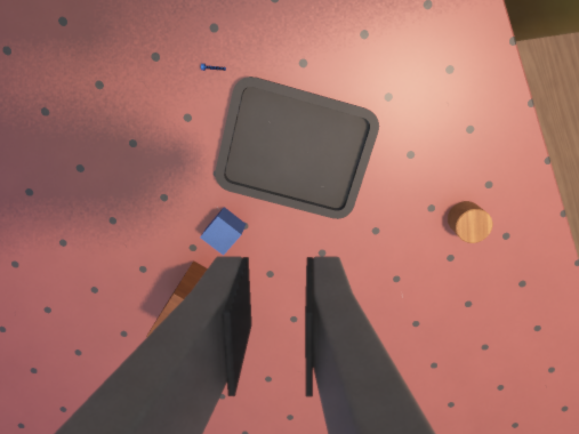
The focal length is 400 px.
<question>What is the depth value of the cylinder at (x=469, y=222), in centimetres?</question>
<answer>33.5</answer>
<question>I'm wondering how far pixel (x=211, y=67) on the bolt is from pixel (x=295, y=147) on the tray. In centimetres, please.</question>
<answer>9.4</answer>
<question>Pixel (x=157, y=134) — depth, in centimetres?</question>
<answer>34.4</answer>
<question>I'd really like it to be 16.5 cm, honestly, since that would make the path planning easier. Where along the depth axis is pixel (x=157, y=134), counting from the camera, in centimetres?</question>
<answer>34.4</answer>
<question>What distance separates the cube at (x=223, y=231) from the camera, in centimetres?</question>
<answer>34.5</answer>
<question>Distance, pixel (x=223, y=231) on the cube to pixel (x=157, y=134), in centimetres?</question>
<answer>10.1</answer>
